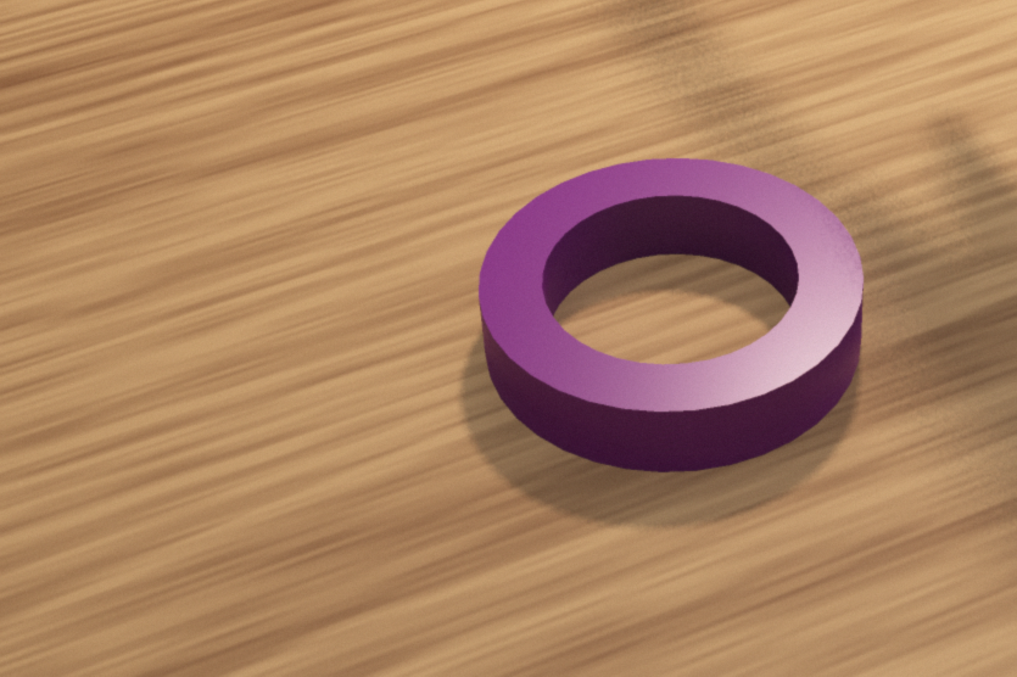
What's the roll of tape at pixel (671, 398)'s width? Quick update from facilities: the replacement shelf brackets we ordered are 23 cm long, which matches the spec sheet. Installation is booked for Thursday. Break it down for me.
Depth: about 61.1 cm
Edges: (481, 315), (861, 315)
Span in pixels = 861 - 481 = 380 px
Focal length: about 2110 px
Physical span = depth * span in pixels / focal length = 61.1 * 380 / 2110 = 11.0 cm
